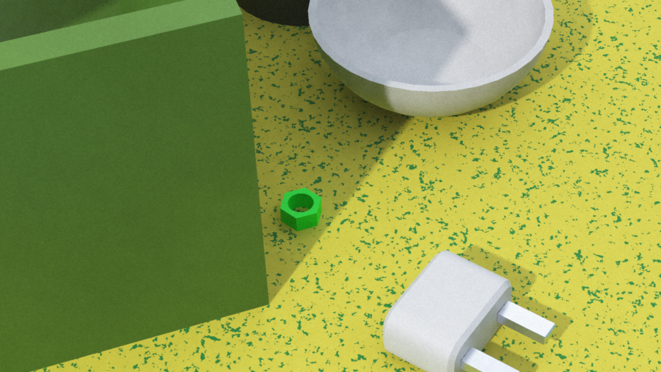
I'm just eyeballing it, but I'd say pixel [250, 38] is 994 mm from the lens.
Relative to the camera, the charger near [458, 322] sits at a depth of 415 mm.
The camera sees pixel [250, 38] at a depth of 543 mm.
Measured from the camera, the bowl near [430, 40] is 533 mm away.
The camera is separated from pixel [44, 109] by 361 mm.
